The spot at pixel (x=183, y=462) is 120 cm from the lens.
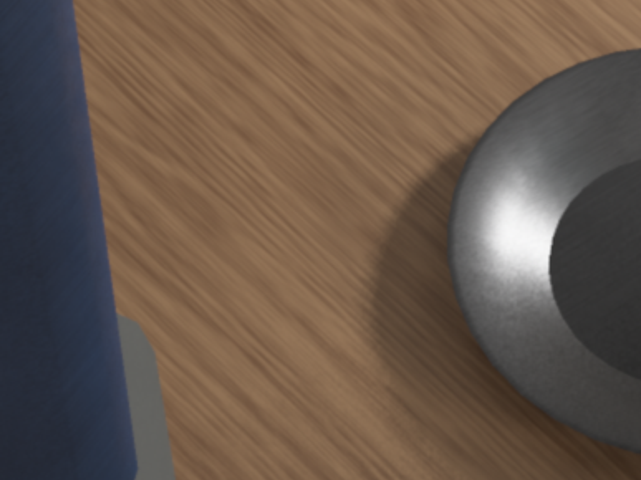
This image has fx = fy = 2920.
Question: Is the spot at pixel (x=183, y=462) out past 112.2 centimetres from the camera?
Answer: Yes.

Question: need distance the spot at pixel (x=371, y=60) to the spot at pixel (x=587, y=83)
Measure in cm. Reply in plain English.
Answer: Straight line: 9.9 centimetres.

